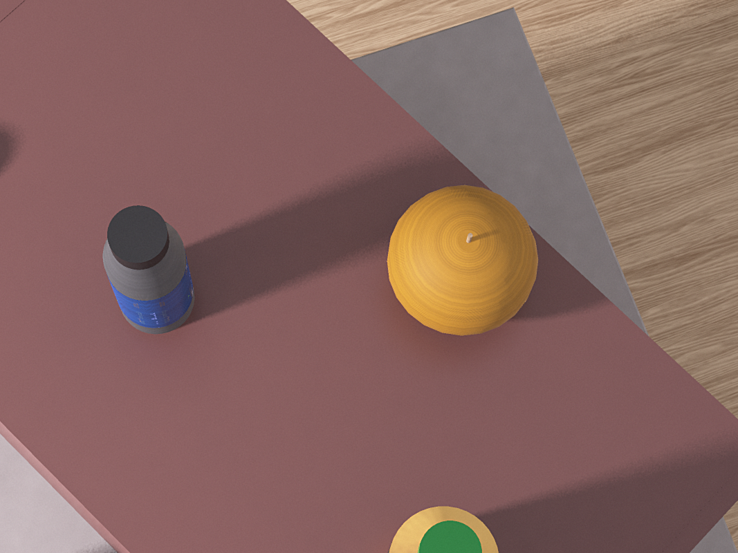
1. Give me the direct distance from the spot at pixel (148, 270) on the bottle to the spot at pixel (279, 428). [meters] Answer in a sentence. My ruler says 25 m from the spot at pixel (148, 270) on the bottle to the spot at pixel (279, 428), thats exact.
It looks closer to 0.14 m, so I'd double-check that 25 m.
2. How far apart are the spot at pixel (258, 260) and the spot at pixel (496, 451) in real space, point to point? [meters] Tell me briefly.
Approximately 0.173 m.
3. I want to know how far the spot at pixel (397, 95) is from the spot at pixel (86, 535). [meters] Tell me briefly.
Estimated: 0.44 m.
